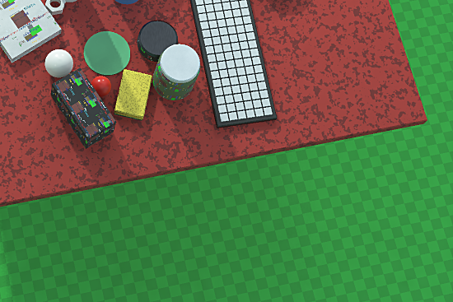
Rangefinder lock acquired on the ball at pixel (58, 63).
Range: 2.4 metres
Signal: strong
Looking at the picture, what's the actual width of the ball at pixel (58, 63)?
0.05 metres
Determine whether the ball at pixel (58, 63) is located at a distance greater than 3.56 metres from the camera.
no
